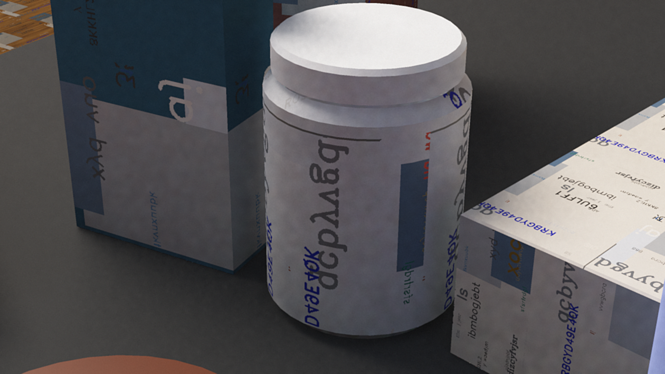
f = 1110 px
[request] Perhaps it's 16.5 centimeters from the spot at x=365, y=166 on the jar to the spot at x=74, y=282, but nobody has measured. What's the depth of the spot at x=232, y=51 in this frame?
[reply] roughly 43.8 centimeters
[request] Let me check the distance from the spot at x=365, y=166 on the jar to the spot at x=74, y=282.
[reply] roughly 15.3 centimeters
